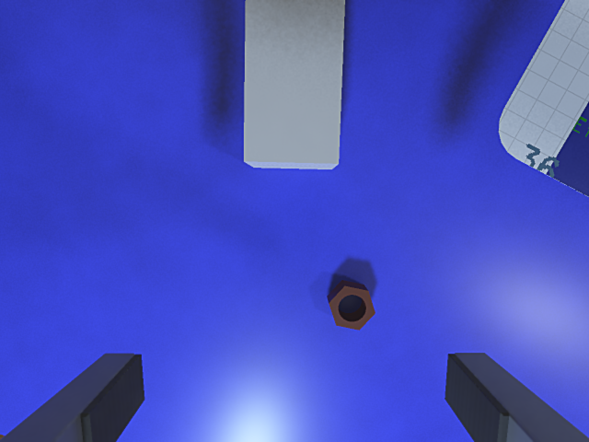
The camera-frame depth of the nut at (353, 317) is 14.3cm.
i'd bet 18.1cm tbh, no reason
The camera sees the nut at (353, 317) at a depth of 14.3cm.
